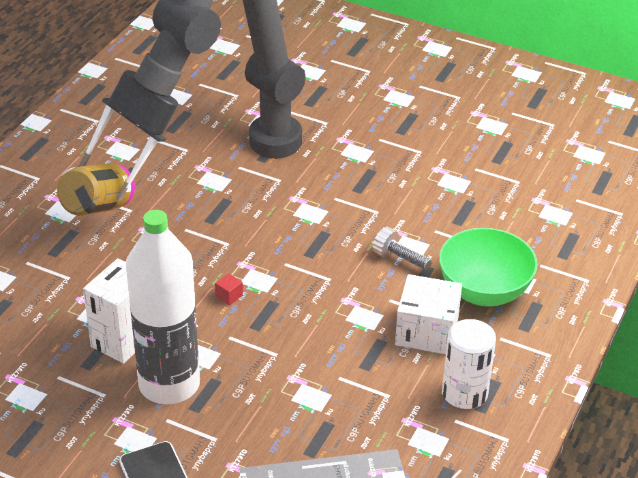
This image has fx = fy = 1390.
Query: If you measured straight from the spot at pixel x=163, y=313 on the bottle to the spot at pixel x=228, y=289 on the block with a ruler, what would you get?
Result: Approx. 0.9 feet.
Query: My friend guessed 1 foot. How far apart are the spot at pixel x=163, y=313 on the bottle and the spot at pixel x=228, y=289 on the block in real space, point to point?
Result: Approx. 0.9 feet.
